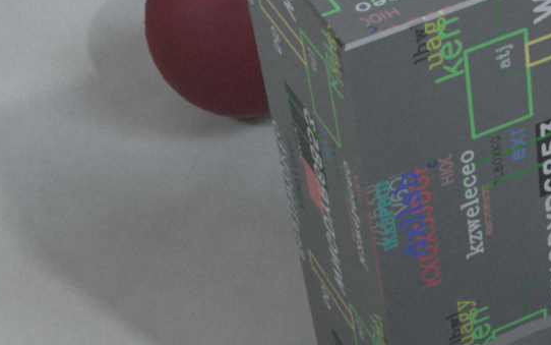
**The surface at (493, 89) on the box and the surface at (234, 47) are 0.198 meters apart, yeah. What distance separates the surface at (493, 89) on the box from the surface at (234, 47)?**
0.198 meters

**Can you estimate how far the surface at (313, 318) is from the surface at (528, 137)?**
0.118 meters

